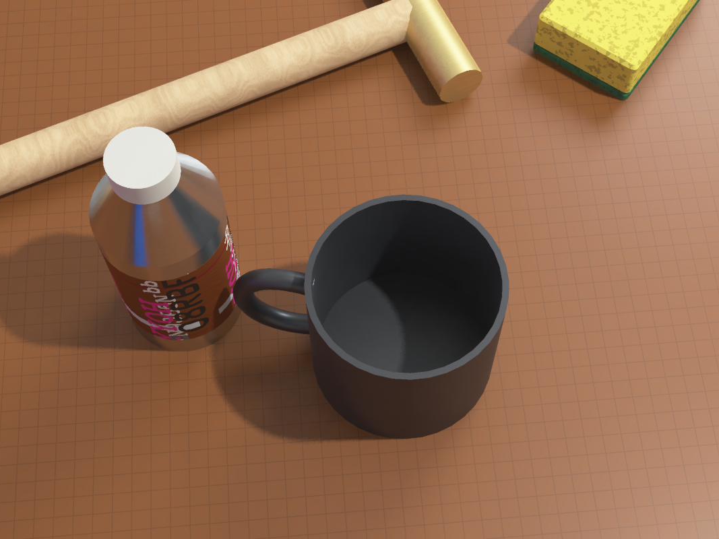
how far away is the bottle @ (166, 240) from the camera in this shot 20 inches
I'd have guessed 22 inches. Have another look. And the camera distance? 20 inches
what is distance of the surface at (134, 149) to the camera 19.3 inches
